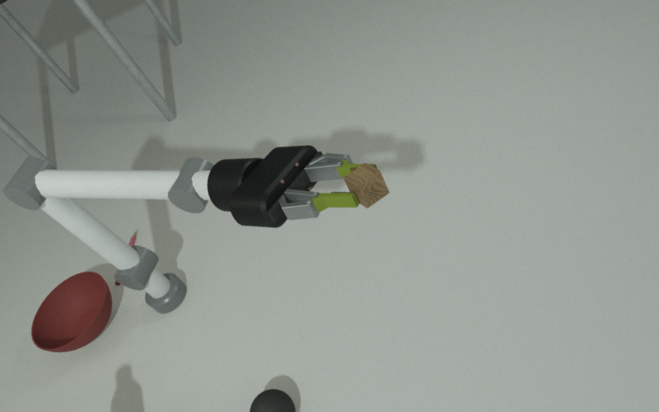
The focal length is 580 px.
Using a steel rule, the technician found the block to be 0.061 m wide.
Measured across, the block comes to 0.061 m.
